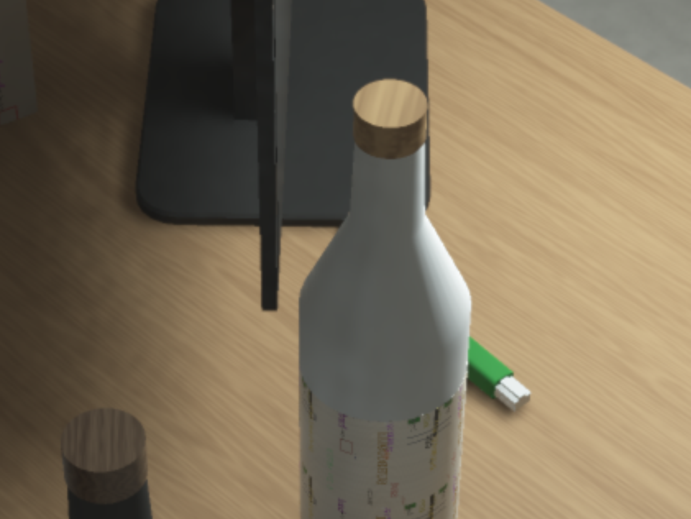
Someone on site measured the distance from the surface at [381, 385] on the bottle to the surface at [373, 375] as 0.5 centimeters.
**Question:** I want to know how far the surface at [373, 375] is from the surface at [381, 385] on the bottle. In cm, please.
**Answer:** 0.5 centimeters

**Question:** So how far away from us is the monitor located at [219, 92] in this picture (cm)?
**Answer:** Around 102.5 centimeters

